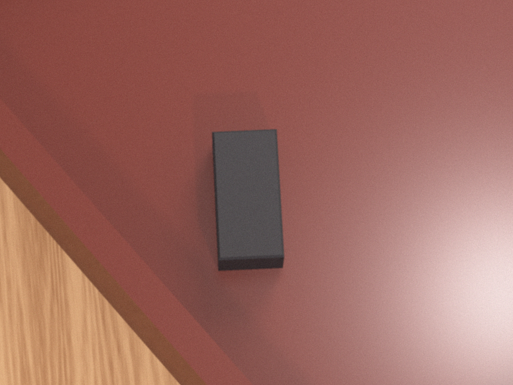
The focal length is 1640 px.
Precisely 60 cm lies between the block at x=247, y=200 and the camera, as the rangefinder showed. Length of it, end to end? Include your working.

Distance from the camera ≈ 60.0 cm (from the question)
Edge pixels: (244, 130), (251, 269)
Span in pixels = √((251 - 244)² + (269 - 130)²) = 139 px
Real span = distance from the camera × span in pixels / focal length = 60.0 × 139 / 1640 = 5.1 cm
